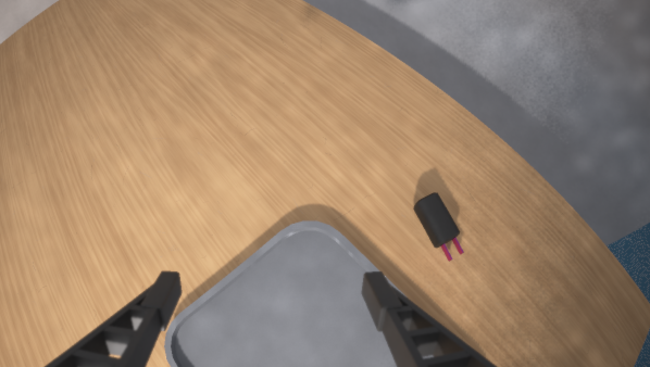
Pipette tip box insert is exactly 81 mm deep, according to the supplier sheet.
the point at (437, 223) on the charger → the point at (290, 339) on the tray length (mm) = 153
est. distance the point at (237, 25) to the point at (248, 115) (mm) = 165
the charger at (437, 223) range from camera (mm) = 275
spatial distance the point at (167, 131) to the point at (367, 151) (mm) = 214
